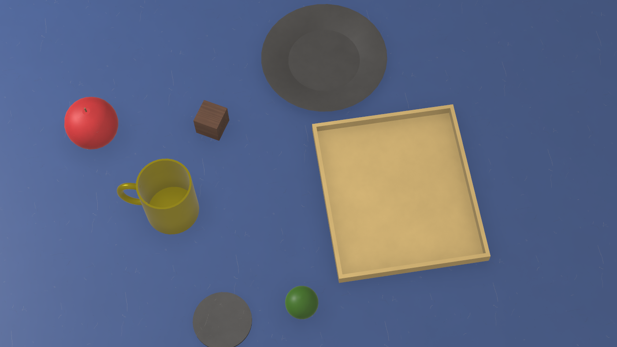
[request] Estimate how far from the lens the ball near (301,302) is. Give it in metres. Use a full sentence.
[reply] The camera sees the ball near (301,302) at a depth of 1.42 metres.
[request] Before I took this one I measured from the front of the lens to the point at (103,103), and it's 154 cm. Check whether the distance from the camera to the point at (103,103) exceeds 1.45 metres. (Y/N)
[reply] Y
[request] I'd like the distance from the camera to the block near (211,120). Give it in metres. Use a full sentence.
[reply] The camera is separated from the block near (211,120) by 1.55 metres.
